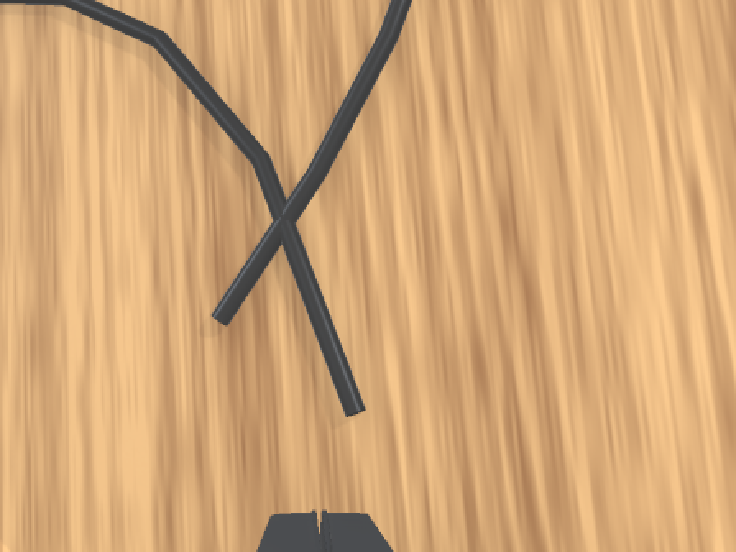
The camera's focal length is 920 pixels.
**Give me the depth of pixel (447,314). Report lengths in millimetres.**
159 mm.

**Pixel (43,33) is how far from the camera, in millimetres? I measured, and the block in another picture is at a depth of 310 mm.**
185 mm.

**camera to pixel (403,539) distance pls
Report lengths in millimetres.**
153 mm.

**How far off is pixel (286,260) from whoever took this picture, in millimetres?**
166 mm.

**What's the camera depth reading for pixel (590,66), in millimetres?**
161 mm.

